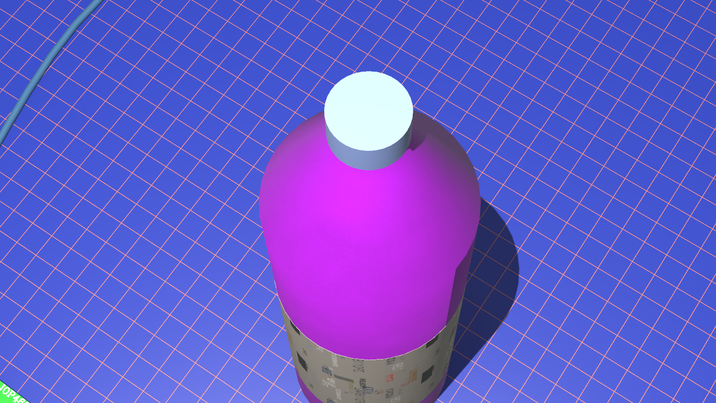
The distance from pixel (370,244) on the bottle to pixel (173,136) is 334 mm.
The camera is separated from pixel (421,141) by 445 mm.
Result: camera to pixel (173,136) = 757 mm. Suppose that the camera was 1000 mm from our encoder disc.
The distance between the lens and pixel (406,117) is 413 mm.
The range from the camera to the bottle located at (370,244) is 450 mm.
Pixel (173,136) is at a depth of 757 mm.
